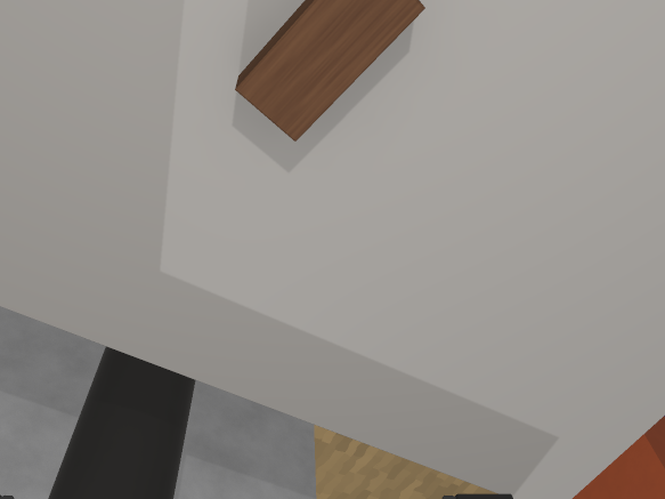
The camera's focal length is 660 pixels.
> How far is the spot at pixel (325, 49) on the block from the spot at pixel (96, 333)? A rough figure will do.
7 inches or so.
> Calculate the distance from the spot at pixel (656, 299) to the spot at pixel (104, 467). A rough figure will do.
approx 15 inches
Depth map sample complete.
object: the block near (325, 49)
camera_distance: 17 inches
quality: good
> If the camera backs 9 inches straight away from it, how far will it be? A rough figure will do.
That comes to 26 inches.
